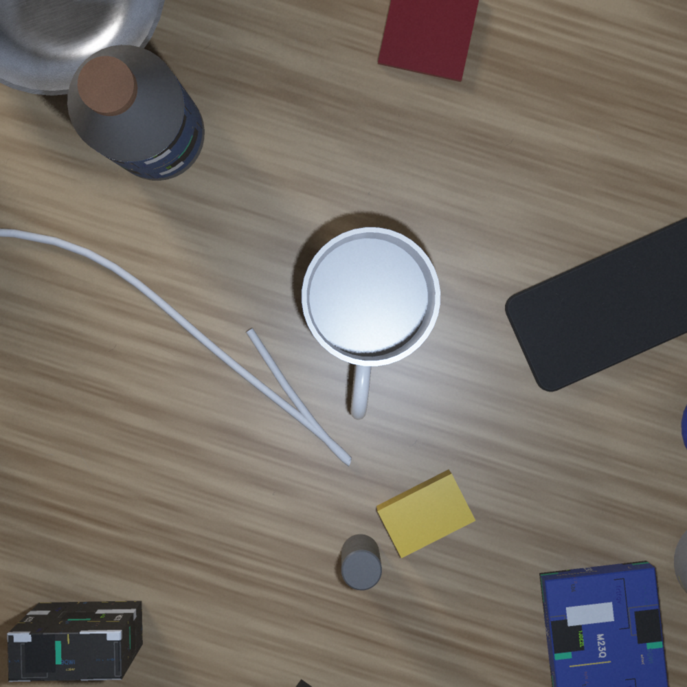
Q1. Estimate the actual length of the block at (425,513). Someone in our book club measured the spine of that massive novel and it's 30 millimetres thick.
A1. 55 millimetres

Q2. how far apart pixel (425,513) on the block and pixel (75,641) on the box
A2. 239 millimetres

